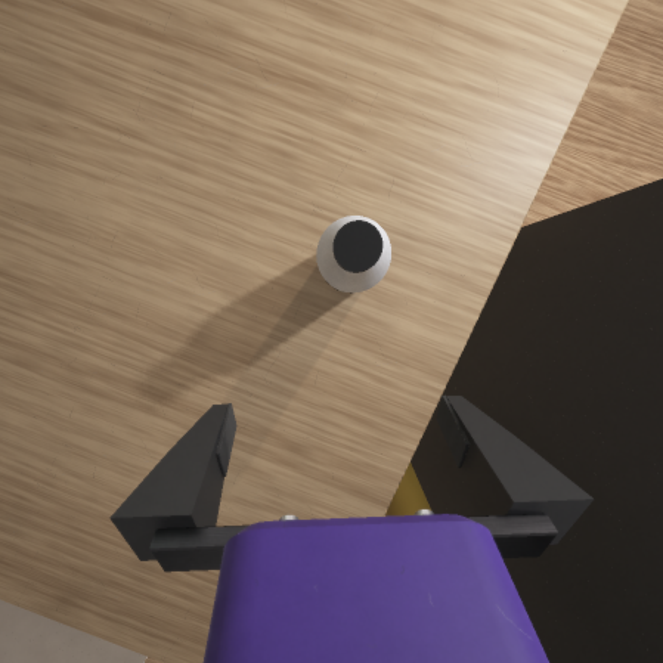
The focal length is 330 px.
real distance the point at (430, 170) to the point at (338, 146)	10 centimeters.
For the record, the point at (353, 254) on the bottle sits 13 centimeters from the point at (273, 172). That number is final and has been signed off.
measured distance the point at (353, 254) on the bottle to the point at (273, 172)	13 centimeters.
